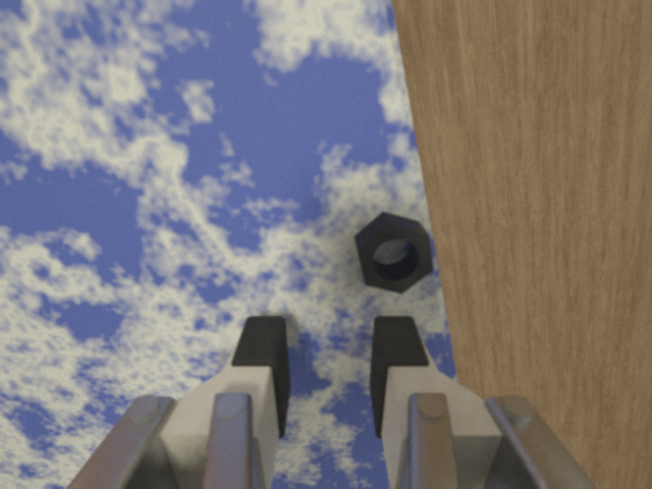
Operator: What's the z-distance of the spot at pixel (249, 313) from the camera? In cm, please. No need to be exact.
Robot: 9
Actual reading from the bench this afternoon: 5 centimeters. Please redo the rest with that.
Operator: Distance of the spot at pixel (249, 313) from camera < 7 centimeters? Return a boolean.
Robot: True
